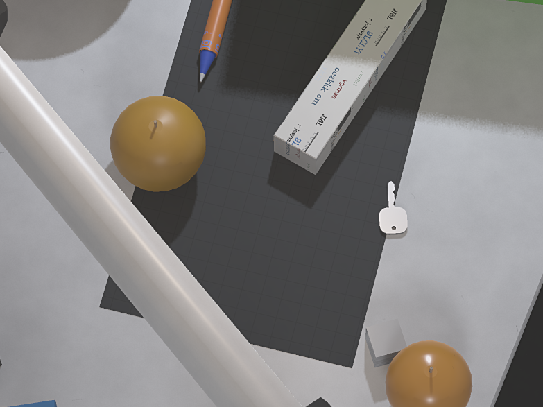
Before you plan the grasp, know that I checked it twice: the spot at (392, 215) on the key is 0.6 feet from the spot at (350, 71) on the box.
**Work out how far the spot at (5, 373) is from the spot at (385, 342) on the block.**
1.5 feet

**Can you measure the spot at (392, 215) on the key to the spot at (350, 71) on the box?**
It's 0.6 feet, as stated.

